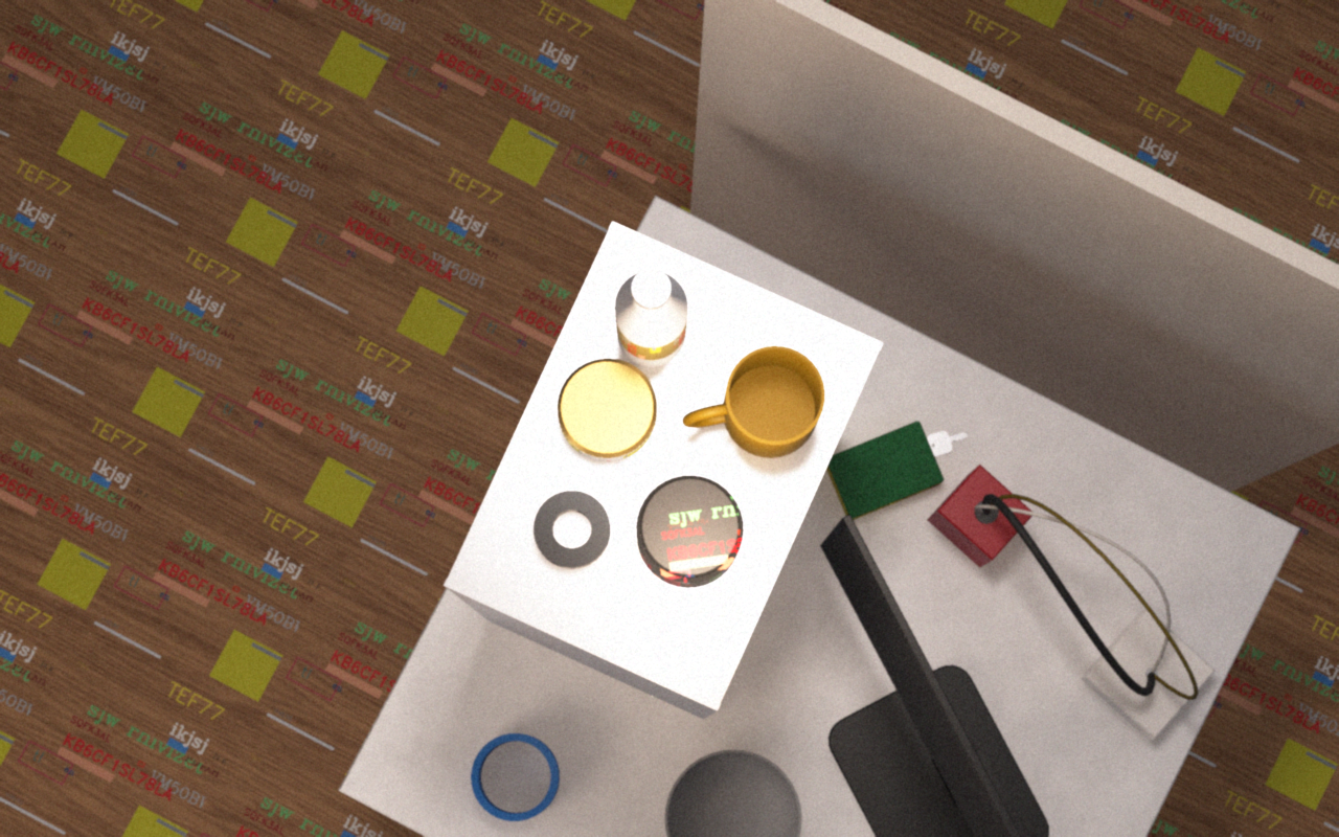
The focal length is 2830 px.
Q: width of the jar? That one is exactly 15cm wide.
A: 15cm.
